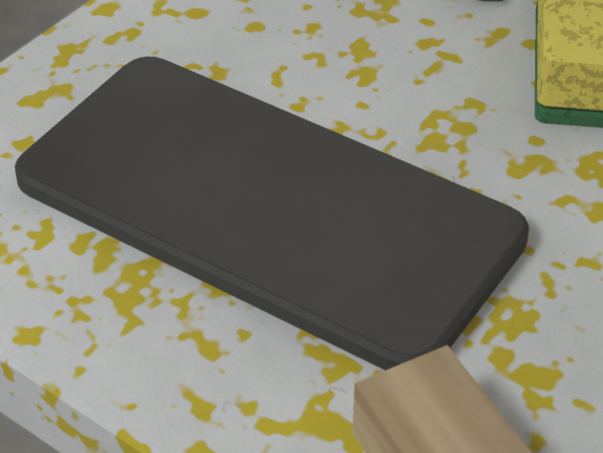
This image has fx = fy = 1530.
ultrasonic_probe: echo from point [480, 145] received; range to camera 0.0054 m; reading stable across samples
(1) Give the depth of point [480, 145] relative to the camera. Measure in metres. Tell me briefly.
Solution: I think there's been a mix-up: it looks like 0.468 m, not 0.0054 m.
